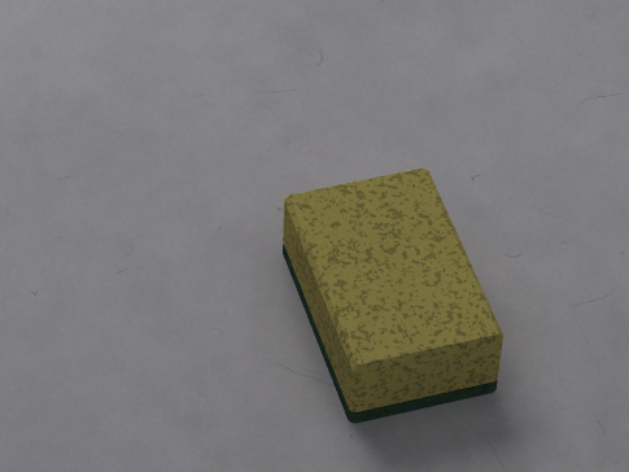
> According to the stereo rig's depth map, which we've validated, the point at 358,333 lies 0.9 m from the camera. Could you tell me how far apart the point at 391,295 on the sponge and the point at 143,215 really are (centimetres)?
approximately 11.5 cm
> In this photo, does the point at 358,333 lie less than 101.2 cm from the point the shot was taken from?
yes
